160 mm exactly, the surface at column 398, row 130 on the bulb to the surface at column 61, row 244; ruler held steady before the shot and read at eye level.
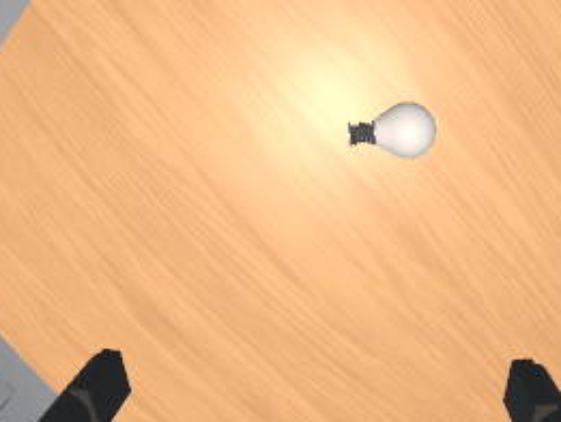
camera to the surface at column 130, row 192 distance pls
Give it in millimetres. approx. 186 mm
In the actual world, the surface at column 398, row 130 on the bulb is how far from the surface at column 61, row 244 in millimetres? 160 mm
